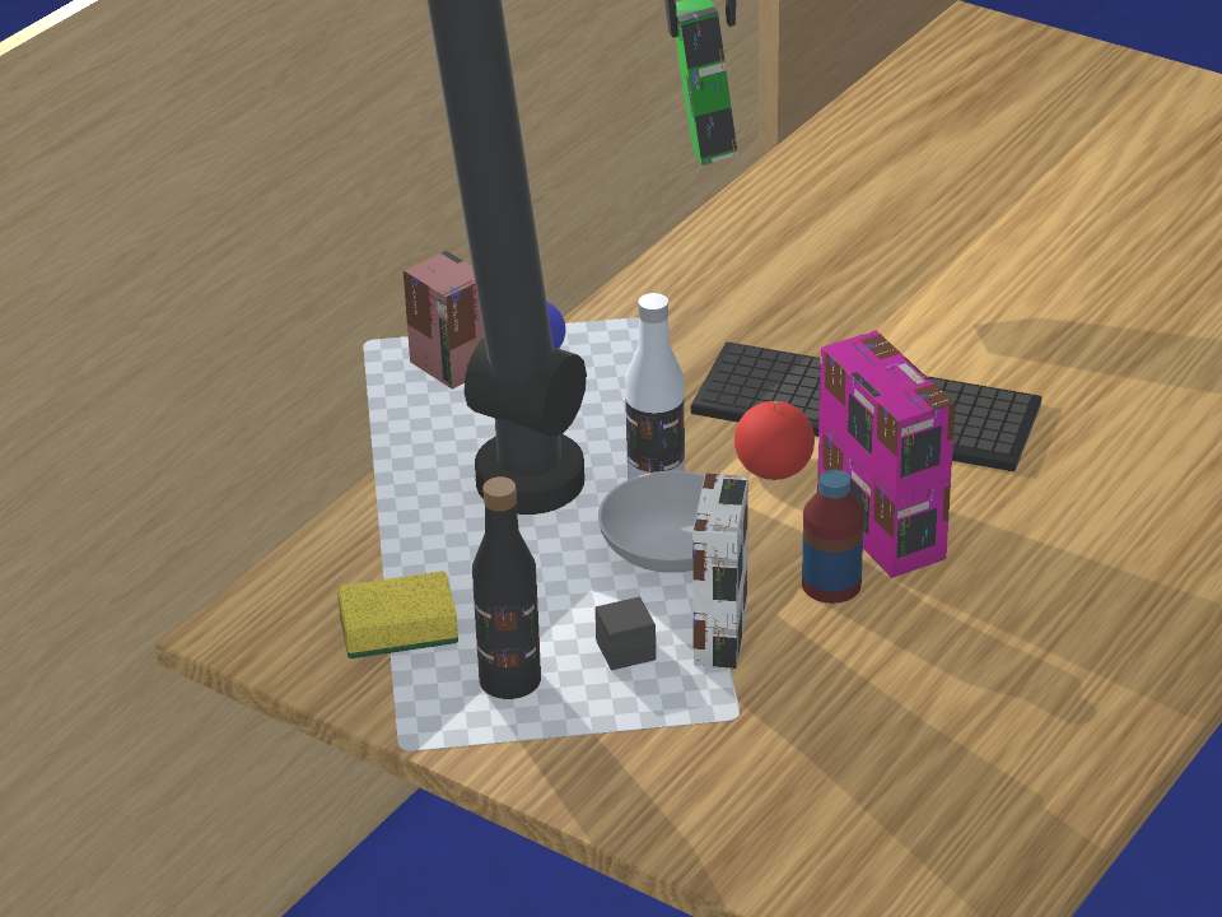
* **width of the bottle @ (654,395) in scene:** 0.06 meters
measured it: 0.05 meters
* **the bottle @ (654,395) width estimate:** 0.05 meters
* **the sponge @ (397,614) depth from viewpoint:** 2.41 meters
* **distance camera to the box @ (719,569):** 2.34 meters
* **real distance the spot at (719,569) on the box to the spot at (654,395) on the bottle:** 0.23 meters
